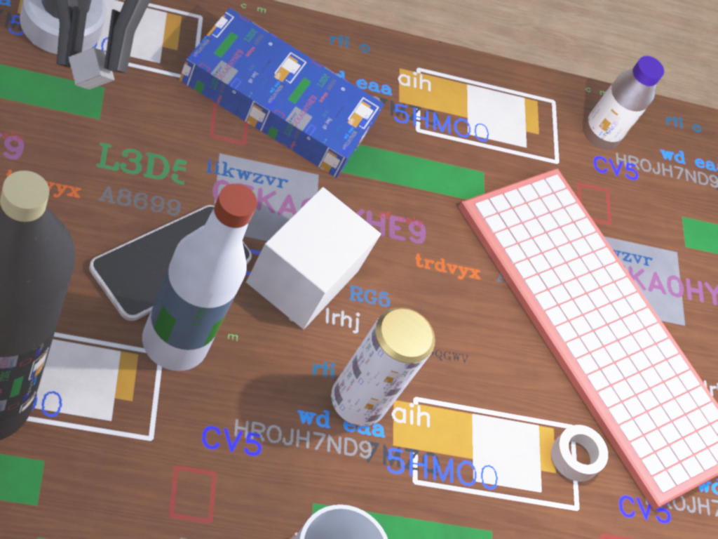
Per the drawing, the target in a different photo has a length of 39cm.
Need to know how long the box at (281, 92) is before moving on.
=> about 18.8cm
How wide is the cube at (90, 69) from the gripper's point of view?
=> about 2.3cm
